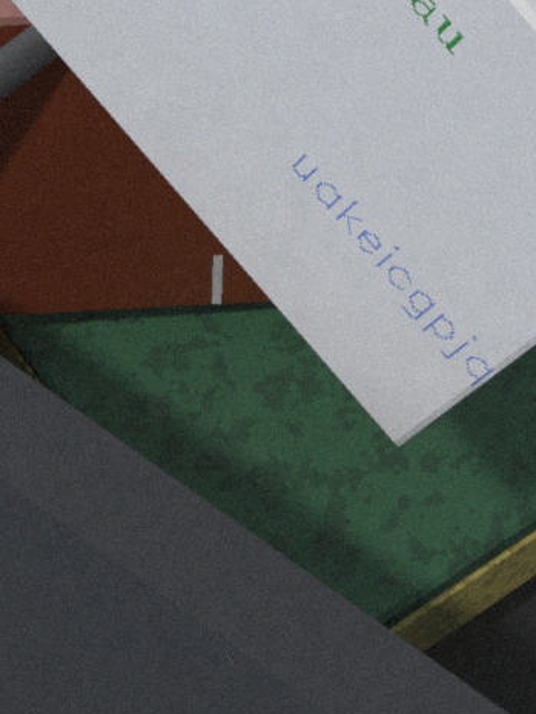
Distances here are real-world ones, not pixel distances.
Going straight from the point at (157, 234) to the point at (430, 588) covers 0.07 m.
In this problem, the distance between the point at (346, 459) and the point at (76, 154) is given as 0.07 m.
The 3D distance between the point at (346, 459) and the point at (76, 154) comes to 0.07 m.
